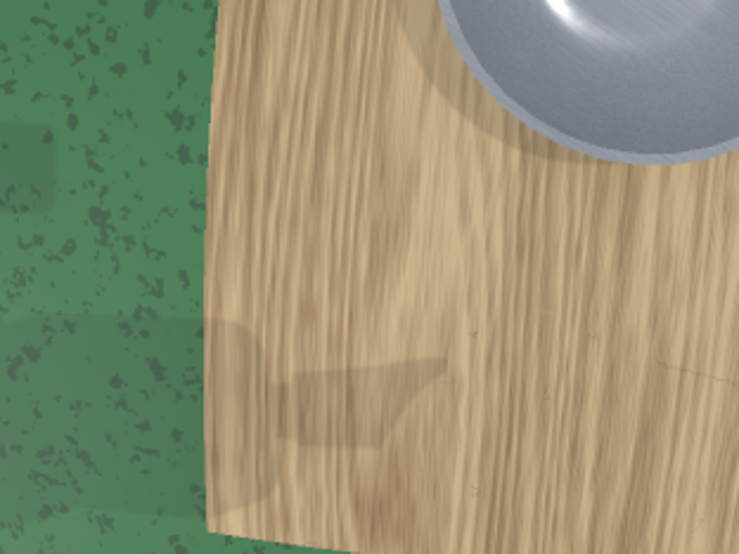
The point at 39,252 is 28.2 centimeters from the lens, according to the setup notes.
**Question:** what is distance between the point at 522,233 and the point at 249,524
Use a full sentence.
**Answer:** A straight line from the point at 522,233 to the point at 249,524 would be 11.5 centimeters long.

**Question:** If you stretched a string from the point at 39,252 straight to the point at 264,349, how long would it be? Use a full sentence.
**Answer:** The segment joining the point at 39,252 and the point at 264,349 has a length of 6.9 centimeters.

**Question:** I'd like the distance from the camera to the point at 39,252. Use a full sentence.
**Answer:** The range from the camera to the point at 39,252 is 28.2 centimeters.

